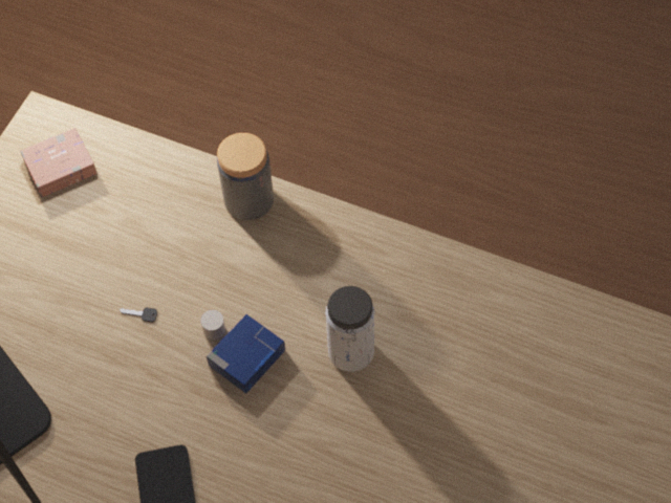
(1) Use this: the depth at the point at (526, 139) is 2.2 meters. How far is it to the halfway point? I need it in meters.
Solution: 1.1 meters
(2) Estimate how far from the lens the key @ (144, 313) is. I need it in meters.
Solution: 1.38 meters
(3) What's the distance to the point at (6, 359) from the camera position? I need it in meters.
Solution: 1.35 meters
